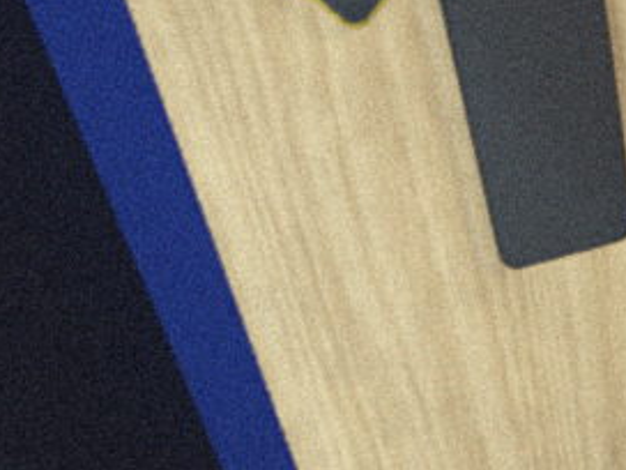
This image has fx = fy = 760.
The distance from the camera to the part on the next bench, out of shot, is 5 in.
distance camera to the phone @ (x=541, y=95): 14 in
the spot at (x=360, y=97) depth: 15 in
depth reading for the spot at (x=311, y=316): 16 in
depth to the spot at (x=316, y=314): 16 in
